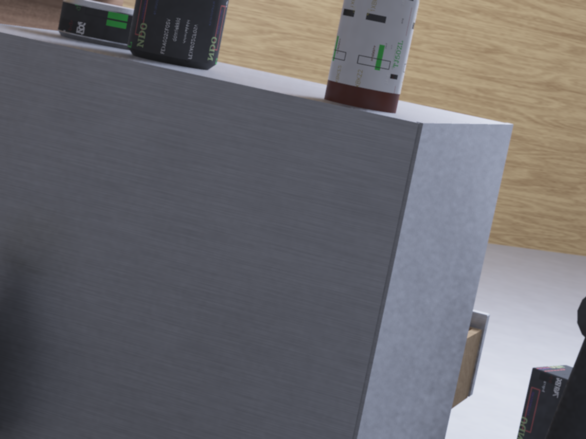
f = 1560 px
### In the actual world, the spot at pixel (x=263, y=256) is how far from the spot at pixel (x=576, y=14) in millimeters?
Around 3524 mm.

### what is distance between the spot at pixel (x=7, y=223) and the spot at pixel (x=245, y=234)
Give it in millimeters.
Around 200 mm.

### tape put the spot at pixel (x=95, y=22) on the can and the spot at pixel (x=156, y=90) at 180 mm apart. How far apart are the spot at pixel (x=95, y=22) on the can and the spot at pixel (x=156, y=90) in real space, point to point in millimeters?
180 mm.

